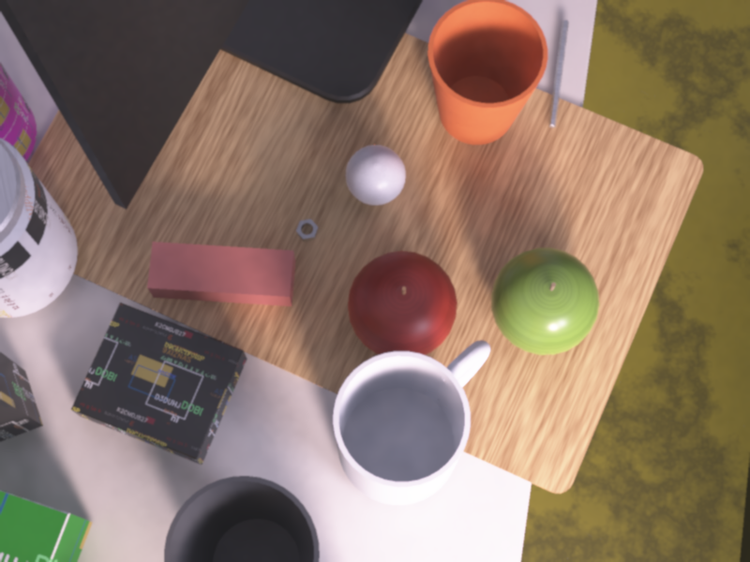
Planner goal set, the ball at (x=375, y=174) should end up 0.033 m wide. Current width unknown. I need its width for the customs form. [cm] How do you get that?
Depth ≈ 85.7 cm
Opposite edges: (346, 175), (404, 175)
Size in pixels = 404 − 346 = 58 px
Focal length ≈ 1310 px
Physical size = depth × size in pixels ÷ focal length = 85.7 × 58 ÷ 1310 = 3.8 cm
